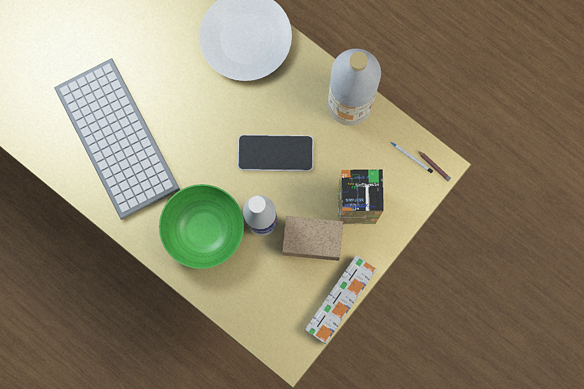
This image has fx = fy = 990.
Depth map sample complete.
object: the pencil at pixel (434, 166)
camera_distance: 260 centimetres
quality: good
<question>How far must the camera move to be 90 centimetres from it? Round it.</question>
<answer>It works out to 170 centimetres.</answer>
